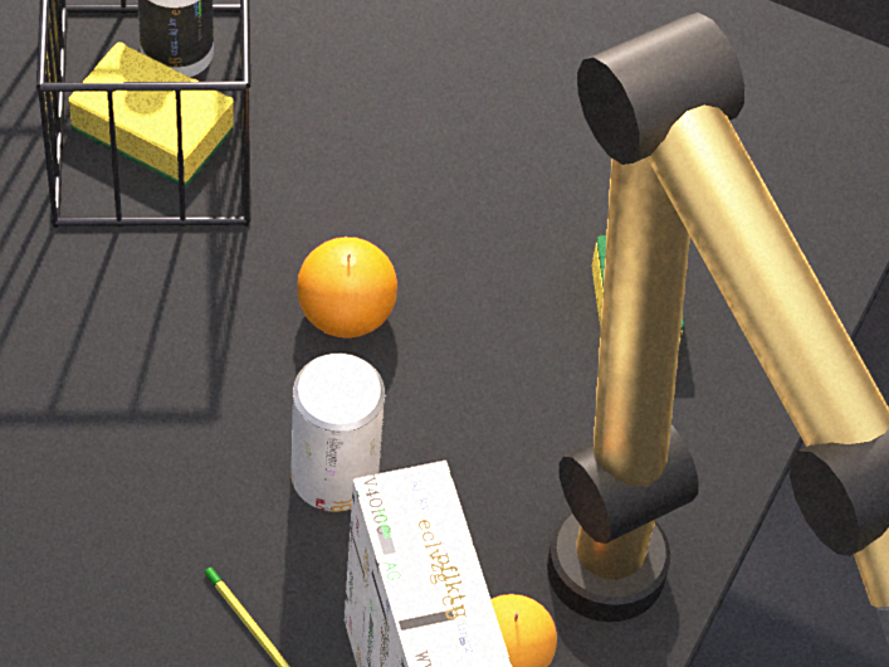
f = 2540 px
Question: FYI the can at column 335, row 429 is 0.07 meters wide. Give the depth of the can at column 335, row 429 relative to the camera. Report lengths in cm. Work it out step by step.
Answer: True span ≈ 7.0 cm (your figure)
Edges: (291, 431), (382, 434)
Span in the image = √((382 − 291)² + (434 − 431)²) = 91 px
Distance from the camera = focal length × true span / span in the image = 2540 × 7.0 / 91 = 195.4 cm
